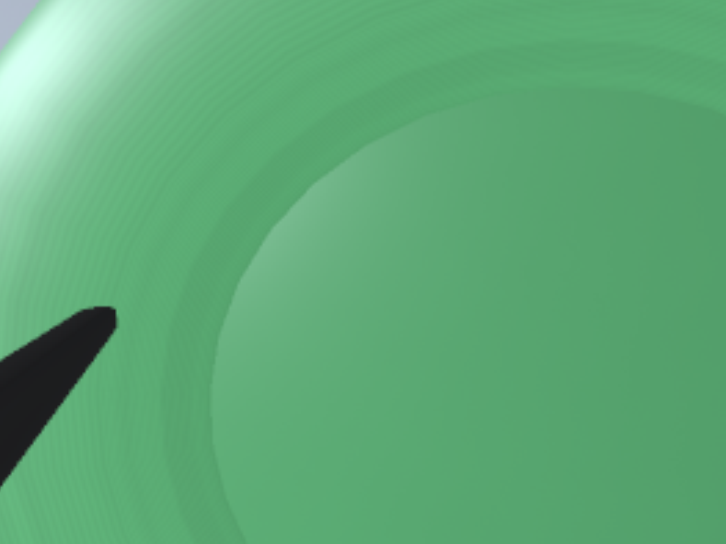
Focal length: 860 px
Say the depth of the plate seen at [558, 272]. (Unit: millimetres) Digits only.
164
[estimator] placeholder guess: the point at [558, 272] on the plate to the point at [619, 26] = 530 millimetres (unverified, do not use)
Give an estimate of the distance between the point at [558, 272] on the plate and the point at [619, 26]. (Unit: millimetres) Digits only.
49
